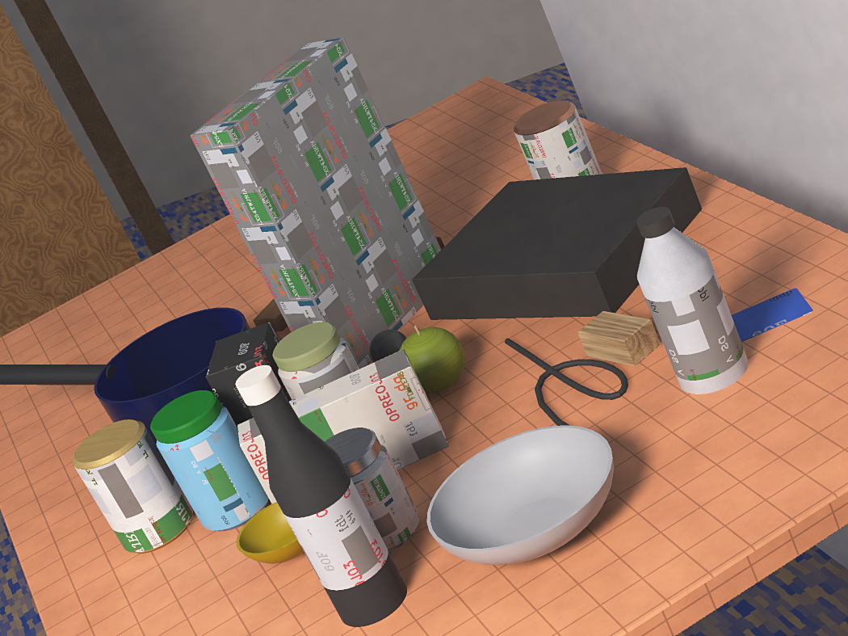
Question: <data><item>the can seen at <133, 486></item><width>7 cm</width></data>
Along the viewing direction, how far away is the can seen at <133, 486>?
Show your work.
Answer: Actual span ≈ 7.0 cm, as given
Edges: (99, 507), (167, 466)
Span in the image = sqrt((167 - 99)^2 + (507 - 466)^2) = 79 px
Focal length ≈ 1750 px
Distance from the camera = focal length * actual span / span in the image = 1750 * 7.0 / 79 = 155.1 cm
